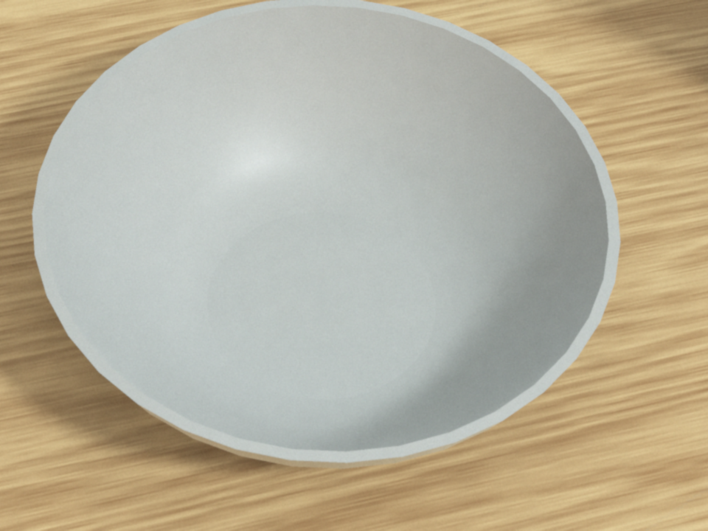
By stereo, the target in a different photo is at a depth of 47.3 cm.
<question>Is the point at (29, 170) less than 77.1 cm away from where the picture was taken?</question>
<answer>Yep</answer>
